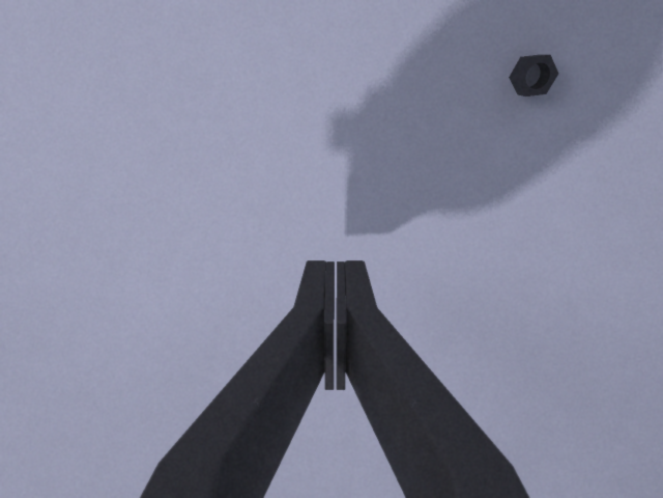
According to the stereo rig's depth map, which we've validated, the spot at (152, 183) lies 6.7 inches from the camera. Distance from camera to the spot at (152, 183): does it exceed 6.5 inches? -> Yes.
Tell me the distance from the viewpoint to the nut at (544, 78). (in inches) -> 6.3
